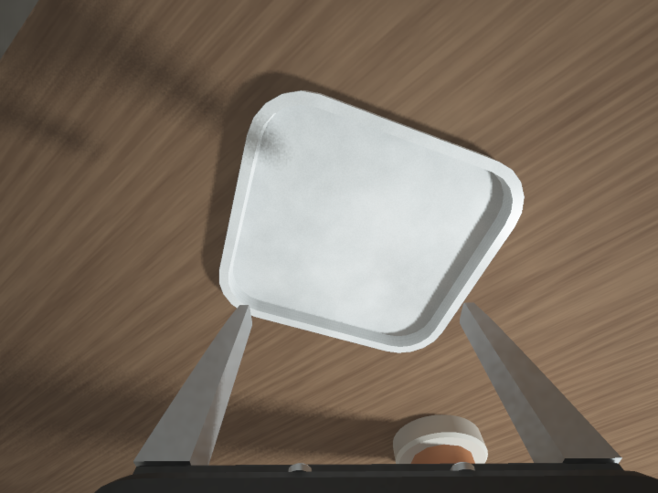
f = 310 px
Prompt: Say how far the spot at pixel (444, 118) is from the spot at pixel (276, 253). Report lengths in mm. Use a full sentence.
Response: As the crow flies, the spot at pixel (444, 118) to the spot at pixel (276, 253) is 135 mm.

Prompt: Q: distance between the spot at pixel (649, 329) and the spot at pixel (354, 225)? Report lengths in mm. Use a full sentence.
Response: Going straight from the spot at pixel (649, 329) to the spot at pixel (354, 225) covers 256 mm.

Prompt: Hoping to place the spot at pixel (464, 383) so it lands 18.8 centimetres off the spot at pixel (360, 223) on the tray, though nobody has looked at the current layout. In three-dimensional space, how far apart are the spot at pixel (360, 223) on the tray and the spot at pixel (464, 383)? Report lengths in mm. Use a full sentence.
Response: Going straight from the spot at pixel (360, 223) on the tray to the spot at pixel (464, 383) covers 190 mm.

